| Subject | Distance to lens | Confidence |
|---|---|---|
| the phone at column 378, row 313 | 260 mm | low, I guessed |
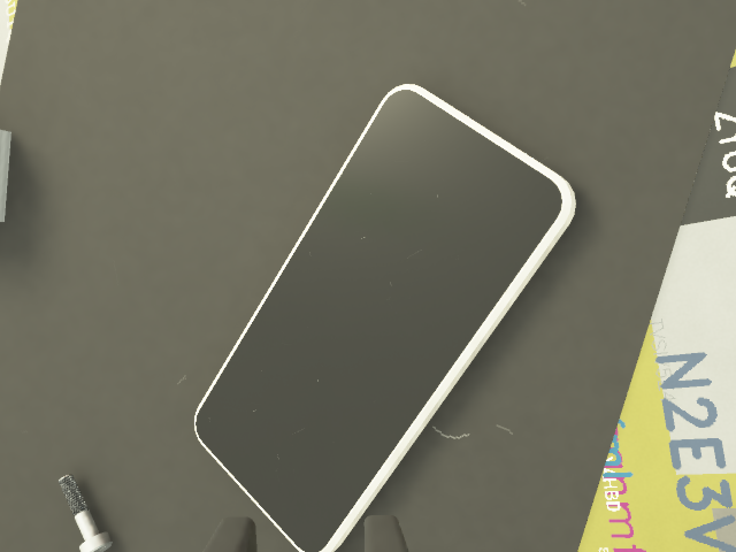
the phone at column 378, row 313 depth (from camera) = 225 mm
